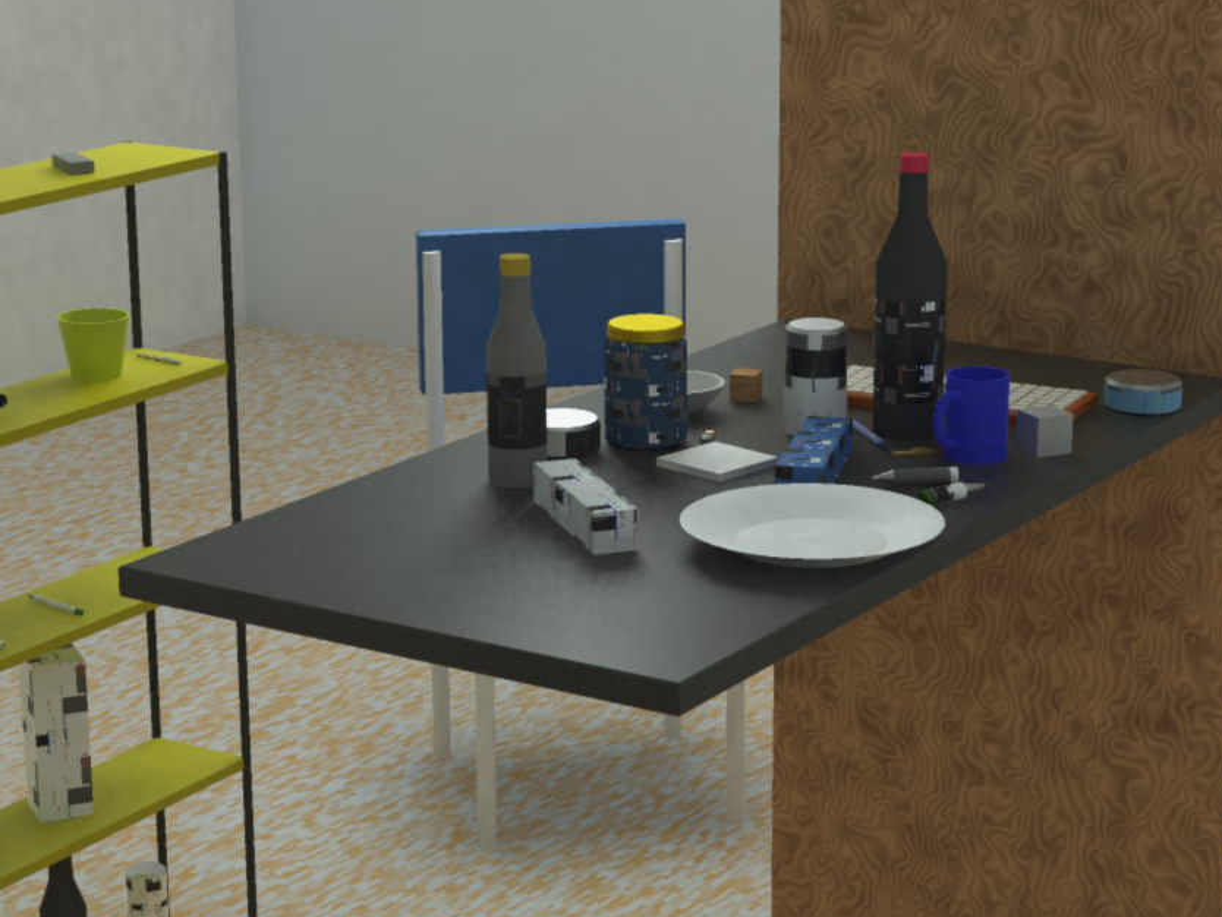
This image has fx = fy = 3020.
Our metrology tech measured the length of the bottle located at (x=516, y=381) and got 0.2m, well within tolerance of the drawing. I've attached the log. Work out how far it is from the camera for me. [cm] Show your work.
True span = 20.0 cm (as stated)
Opposite edges: (514, 254), (517, 486)
Span in the image = √((517 - 514)² + (486 - 254)²) = 232 px
Distance from the camera = focal length · true span / span in the image = 3020 · 20.0 / 232 = 260.3 cm
